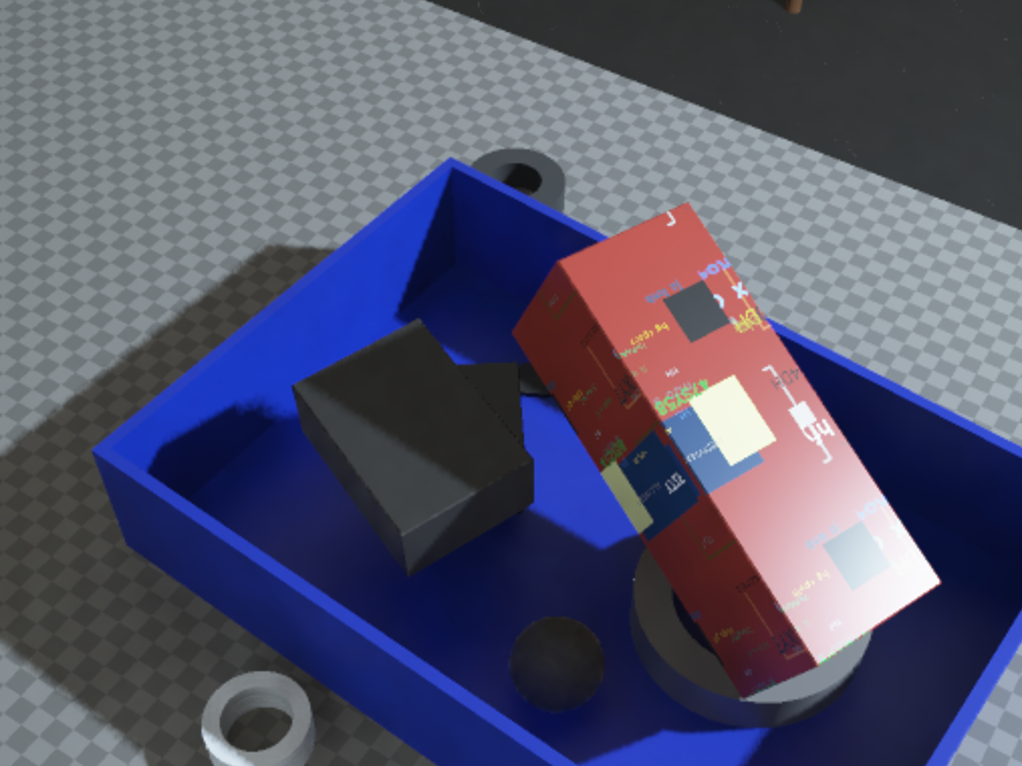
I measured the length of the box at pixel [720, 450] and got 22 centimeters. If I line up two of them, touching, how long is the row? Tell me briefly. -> That would be 44 centimeters.
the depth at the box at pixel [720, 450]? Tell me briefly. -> 63.7 centimeters from the camera.
